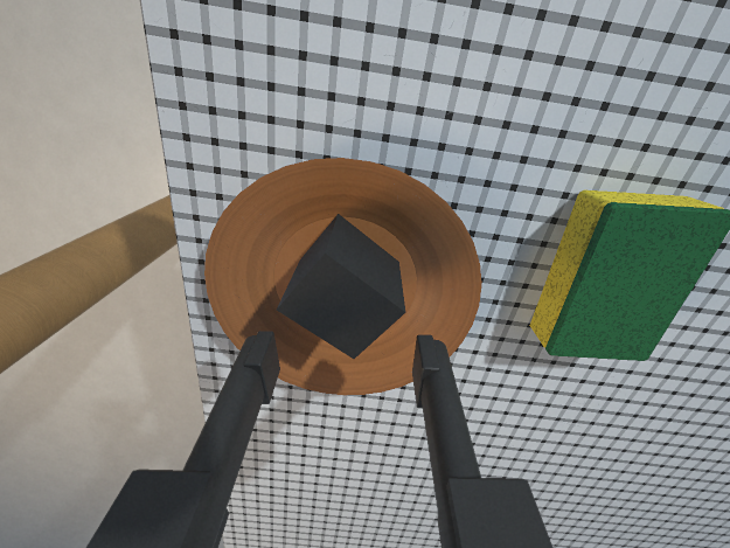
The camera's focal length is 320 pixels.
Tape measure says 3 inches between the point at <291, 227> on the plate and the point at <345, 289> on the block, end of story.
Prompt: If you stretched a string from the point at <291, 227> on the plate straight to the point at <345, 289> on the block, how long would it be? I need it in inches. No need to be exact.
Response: 3 inches

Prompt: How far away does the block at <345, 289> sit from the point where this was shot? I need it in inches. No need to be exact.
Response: 7 inches

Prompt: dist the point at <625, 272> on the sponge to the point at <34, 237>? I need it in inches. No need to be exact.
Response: 59 inches

